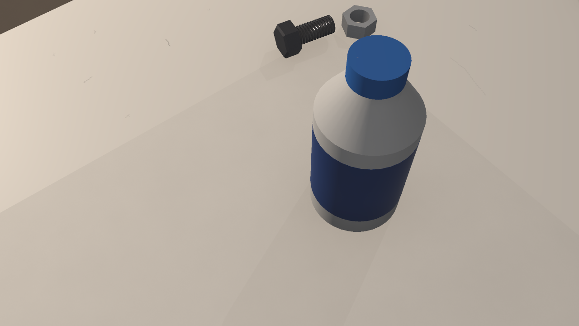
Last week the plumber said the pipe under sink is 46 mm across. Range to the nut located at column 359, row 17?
~427 mm.

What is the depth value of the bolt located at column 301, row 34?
~400 mm.

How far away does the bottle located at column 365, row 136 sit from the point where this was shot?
~244 mm.

